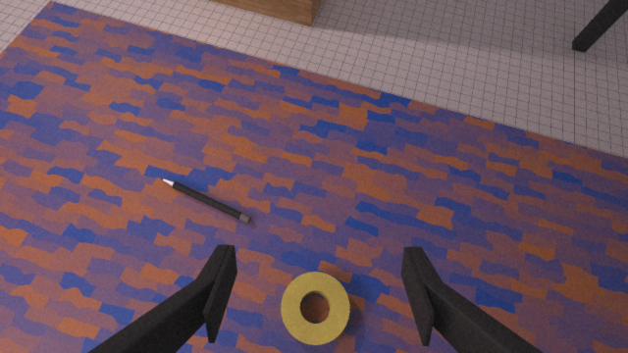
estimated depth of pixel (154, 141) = 45.9 cm
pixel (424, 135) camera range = 47.7 cm
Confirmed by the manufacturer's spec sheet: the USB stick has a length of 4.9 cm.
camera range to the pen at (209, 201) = 41.8 cm
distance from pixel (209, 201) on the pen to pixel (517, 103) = 129.5 cm
